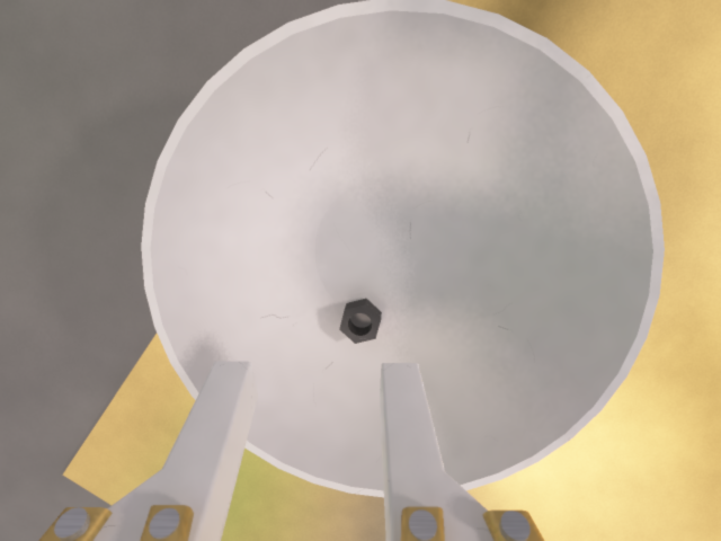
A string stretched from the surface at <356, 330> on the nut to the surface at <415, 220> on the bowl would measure 0.054 metres.
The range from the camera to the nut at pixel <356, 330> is 0.176 metres.
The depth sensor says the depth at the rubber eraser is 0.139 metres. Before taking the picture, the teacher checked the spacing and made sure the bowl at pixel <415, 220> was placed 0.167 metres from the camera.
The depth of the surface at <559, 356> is 0.147 metres.
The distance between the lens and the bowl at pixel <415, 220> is 0.167 metres.
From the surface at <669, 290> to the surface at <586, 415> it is 0.078 metres.
